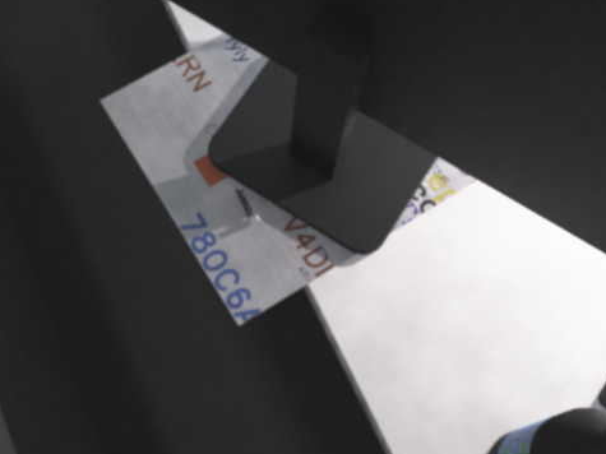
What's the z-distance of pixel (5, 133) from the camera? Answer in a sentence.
Pixel (5, 133) is at a depth of 1966 mm.
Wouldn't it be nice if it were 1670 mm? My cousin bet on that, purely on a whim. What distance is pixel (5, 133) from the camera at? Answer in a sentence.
The range from the camera to pixel (5, 133) is 1966 mm.
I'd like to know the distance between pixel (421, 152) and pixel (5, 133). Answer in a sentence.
In the real scene, pixel (421, 152) and pixel (5, 133) are separated by 1218 mm, point to point.
